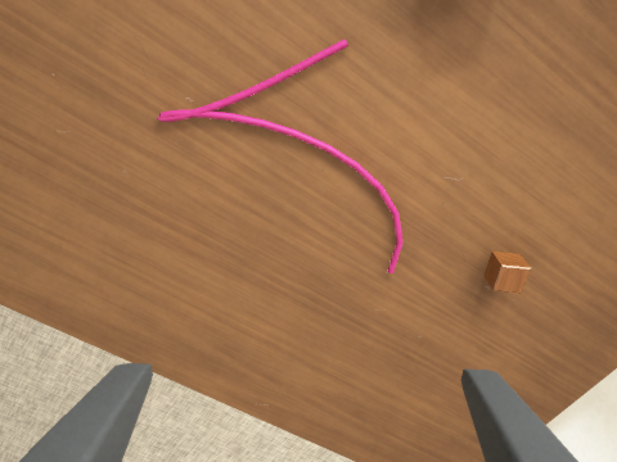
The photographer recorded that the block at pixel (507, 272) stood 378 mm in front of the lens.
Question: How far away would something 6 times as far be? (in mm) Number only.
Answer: 2268

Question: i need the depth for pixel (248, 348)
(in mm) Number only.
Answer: 449

